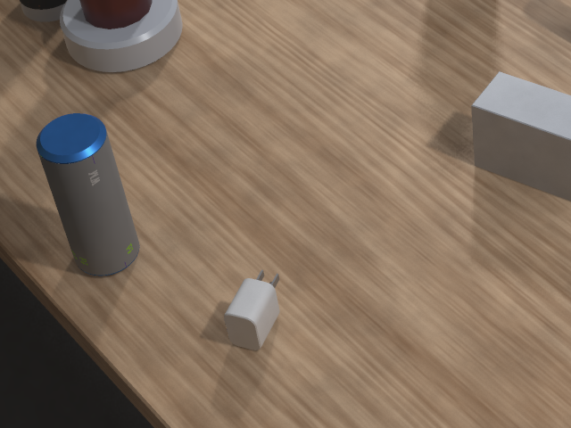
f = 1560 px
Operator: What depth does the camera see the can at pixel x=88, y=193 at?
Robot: Somewhere near 46 in.
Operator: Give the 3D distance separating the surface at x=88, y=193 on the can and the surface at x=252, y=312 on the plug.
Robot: They're about 6 in apart.
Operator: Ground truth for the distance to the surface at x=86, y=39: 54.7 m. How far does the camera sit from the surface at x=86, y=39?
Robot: That 54.7 m doesn't fit this picture. I'd estimate 54.7 in.
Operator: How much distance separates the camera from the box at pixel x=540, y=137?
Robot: Depth: 47.2 in.
